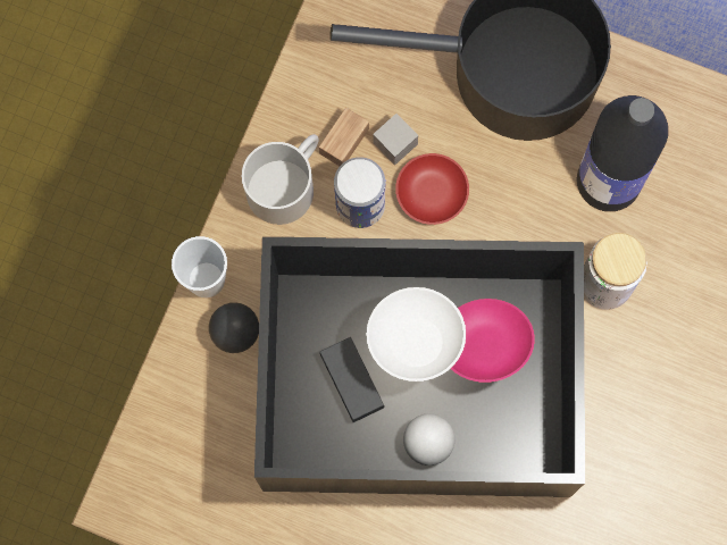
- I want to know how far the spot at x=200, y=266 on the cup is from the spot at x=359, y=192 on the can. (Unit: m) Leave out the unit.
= 0.25
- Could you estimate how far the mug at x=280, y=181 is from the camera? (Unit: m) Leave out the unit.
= 2.45
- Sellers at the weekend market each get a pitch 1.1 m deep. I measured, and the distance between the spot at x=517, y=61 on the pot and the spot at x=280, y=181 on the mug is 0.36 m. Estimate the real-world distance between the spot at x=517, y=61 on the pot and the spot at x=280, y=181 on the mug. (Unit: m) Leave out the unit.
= 0.36
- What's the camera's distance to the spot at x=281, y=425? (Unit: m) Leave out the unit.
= 2.35
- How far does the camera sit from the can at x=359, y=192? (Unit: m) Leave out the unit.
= 2.3
